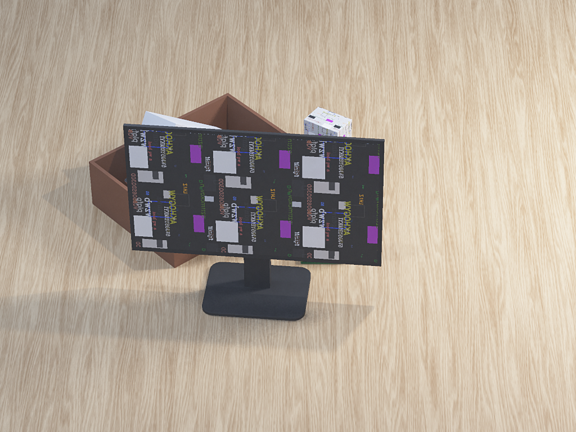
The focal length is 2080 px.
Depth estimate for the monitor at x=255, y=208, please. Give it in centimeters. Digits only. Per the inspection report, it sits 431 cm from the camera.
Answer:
431
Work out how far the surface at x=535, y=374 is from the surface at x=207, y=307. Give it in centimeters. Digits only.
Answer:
71
